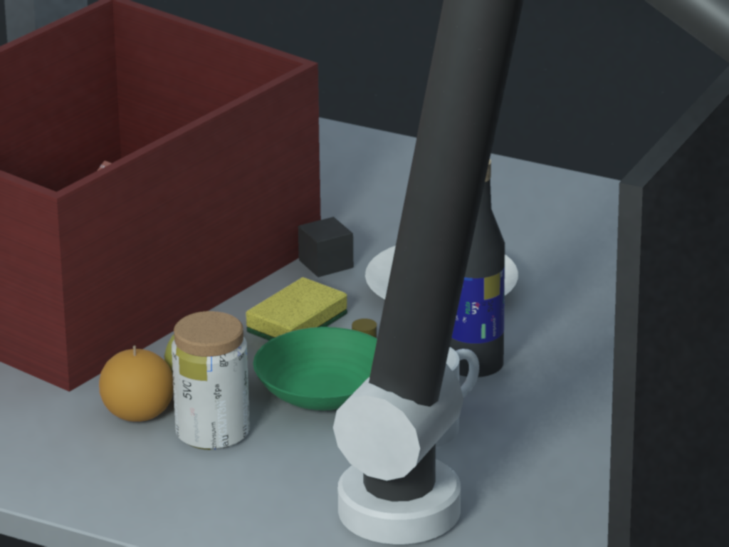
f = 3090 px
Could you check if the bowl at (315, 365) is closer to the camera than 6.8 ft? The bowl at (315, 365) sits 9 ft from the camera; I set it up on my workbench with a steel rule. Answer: No
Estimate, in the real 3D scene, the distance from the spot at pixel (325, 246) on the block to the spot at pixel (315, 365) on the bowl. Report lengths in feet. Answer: 0.6 ft
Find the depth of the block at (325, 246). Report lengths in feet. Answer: 9.5 ft
